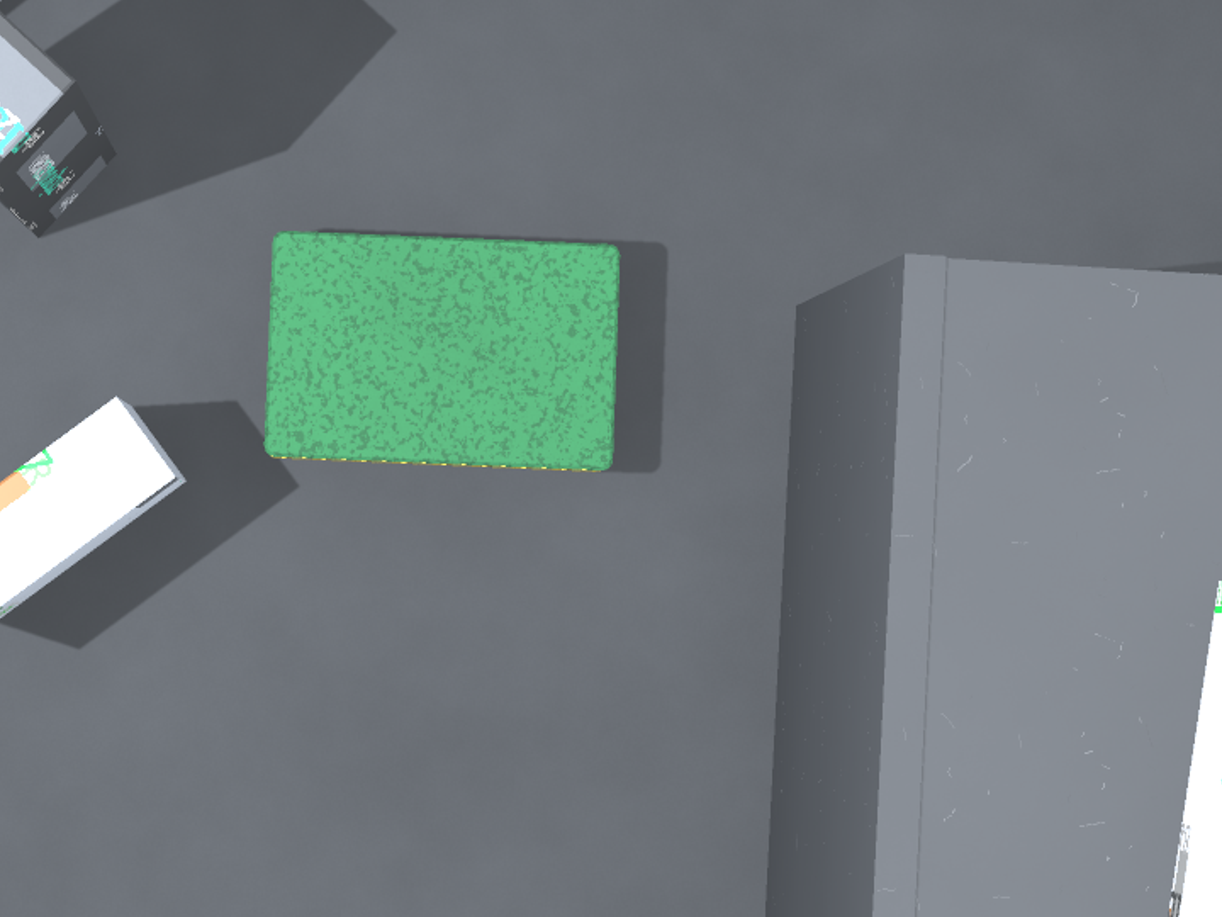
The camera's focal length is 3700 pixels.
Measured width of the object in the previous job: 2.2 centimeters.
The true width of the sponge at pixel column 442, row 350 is 7 centimeters.
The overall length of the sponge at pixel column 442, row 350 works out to 10.7 centimeters.
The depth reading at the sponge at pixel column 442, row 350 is 114.3 centimeters.
